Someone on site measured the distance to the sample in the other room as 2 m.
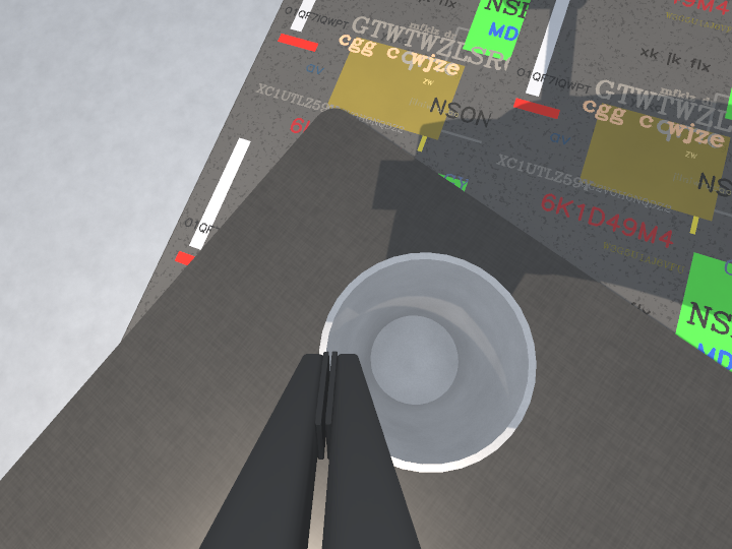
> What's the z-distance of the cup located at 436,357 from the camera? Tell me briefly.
About 0.27 m.
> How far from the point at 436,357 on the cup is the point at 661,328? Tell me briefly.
My estimate is 0.147 m.
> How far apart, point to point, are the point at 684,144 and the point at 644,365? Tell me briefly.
~0.162 m
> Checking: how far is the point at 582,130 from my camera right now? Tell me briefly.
Around 0.303 m.
